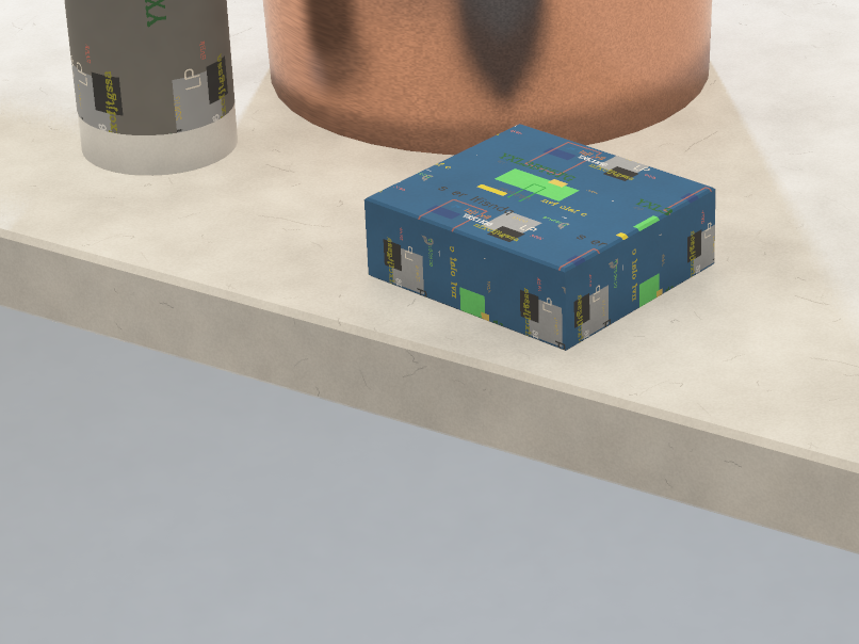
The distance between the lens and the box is 80.3 centimetres.
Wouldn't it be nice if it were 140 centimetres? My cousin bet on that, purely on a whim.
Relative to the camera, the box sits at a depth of 80.3 centimetres.
